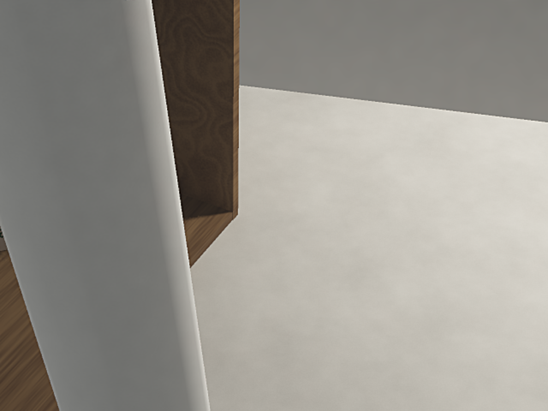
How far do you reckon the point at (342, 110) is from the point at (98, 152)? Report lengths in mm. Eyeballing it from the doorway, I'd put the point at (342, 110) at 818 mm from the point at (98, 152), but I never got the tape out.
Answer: 927 mm
